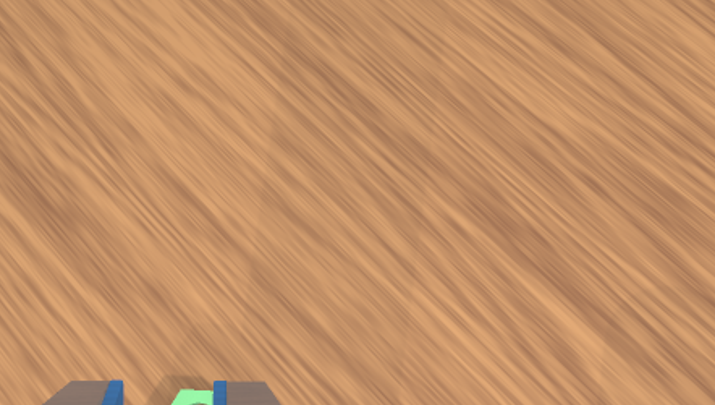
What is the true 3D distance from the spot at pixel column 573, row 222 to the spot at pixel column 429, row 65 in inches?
about 5.4 in

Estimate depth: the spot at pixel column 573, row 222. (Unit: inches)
about 18.4 in

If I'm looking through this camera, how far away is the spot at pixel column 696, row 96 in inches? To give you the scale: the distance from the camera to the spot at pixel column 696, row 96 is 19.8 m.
19.8 m can't be right. It looks like about 19.8 in.

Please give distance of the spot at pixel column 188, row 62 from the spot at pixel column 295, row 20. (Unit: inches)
about 3.2 in

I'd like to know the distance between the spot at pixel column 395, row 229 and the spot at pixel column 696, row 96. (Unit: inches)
about 8.6 in

